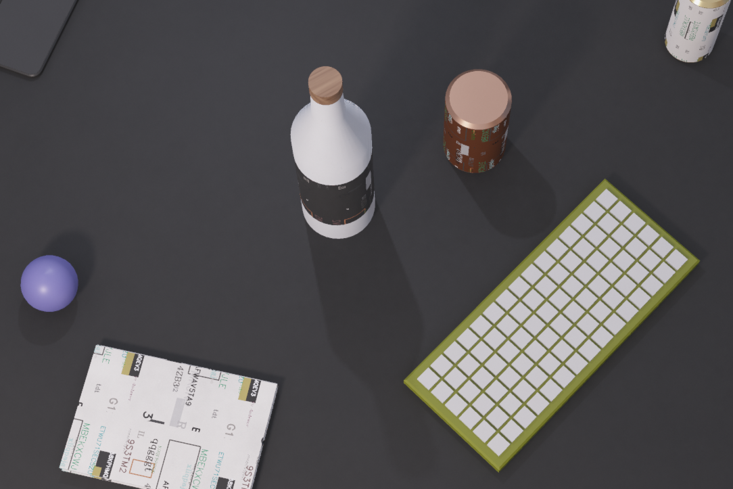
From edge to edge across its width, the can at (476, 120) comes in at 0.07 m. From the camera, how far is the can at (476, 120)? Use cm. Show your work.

True size ~ 7.0 cm (given)
Endpoints: (444, 116), (508, 125)
Size in the image = sqrt((508 - 444)**2 + (125 - 116)**2) = 65 px
Focal length ~ 1680 px
Depth = focal length * true size / size in the image = 1680 * 7.0 / 65 = 180.9 cm
